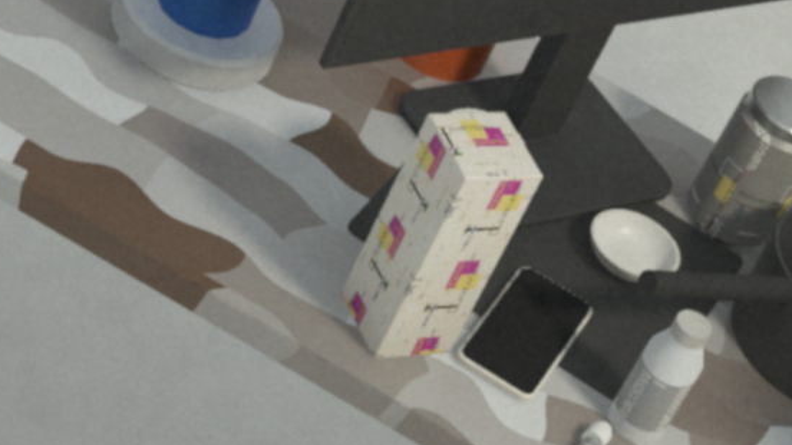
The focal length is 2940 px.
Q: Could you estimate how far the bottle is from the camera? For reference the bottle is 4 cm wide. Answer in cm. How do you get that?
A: Actual span ≈ 4.0 cm, as given
Edges: (637, 361), (687, 391)
Apparent span = sqrt((687 - 637)^2 + (391 - 361)^2) = 58 px
Distance = focal length * actual span / apparent span = 2940 * 4.0 / 58 = 202.8 cm
